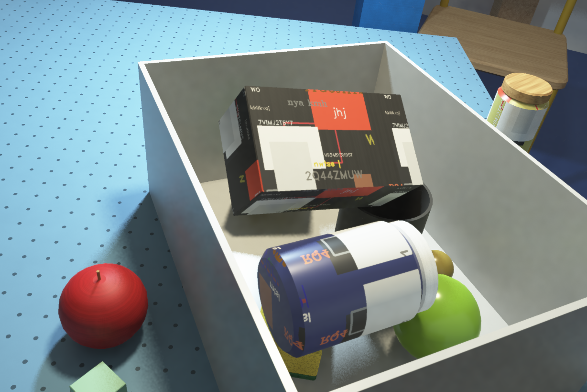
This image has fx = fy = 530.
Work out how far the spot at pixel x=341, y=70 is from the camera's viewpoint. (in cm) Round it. Around 64 centimeters
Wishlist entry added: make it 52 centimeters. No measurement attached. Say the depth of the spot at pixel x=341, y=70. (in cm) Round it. Around 64 centimeters
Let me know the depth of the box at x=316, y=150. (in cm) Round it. Around 42 centimeters
